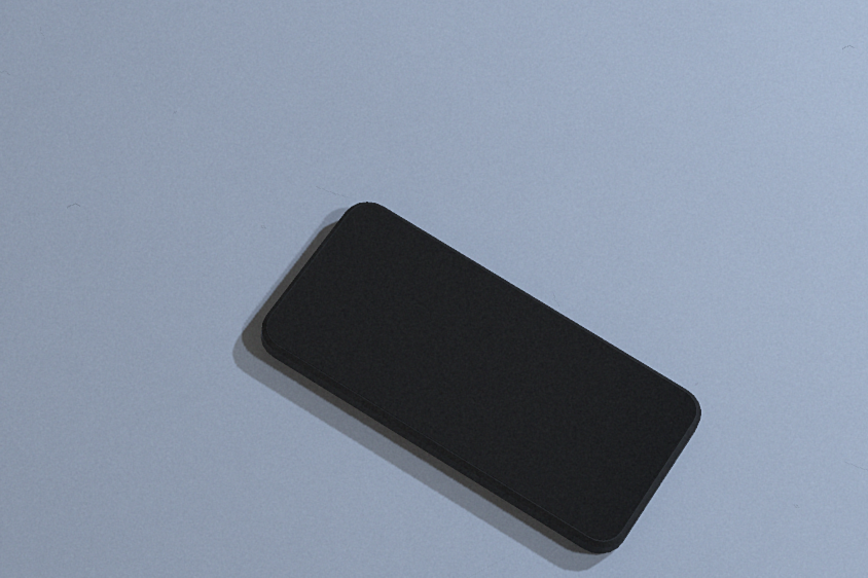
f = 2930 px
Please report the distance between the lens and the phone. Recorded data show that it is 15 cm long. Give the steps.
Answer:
Actual size = 15.0 cm (your figure)
Endpoints: (304, 265), (659, 484)
Apparent size = √((659 - 304)² + (484 - 265)²) = 417 px
Distance from the camera = focal length · actual size / apparent size = 2930 · 15.0 / 417 = 105.4 cm
